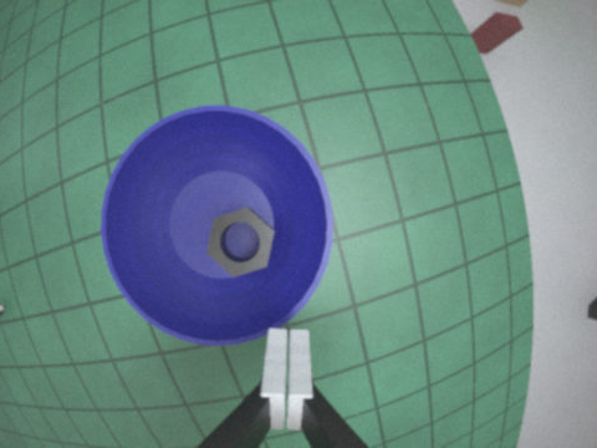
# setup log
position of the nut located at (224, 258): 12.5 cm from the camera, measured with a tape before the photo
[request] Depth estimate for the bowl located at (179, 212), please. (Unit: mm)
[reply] 139
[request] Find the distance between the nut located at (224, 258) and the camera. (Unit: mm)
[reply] 125
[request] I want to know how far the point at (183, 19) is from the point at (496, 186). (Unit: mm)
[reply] 229
